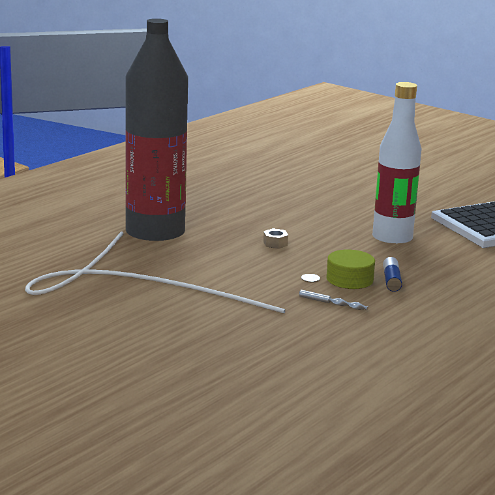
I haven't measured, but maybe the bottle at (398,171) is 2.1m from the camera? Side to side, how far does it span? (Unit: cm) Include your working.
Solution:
Distance ≈ 167.4 cm
Edge pixels: (379, 160), (419, 164)
Span in pixels = √((419 - 379)² + (164 - 160)²) = 40 px
Focal length ≈ 1160 px
True span = distance × span in pixels / focal length = 167.4 × 40 / 1160 = 5.8 cm
